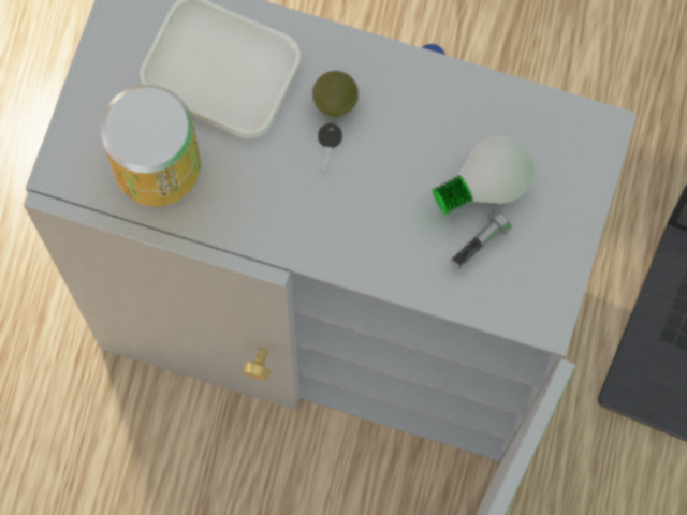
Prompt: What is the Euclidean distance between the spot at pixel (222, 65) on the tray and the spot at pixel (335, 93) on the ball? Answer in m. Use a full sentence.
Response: The 3D distance between the spot at pixel (222, 65) on the tray and the spot at pixel (335, 93) on the ball comes to 0.11 metres.

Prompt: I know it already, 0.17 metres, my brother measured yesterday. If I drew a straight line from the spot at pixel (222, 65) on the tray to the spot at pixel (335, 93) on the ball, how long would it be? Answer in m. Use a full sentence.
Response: The segment joining the spot at pixel (222, 65) on the tray and the spot at pixel (335, 93) on the ball has a length of 0.17 metres.

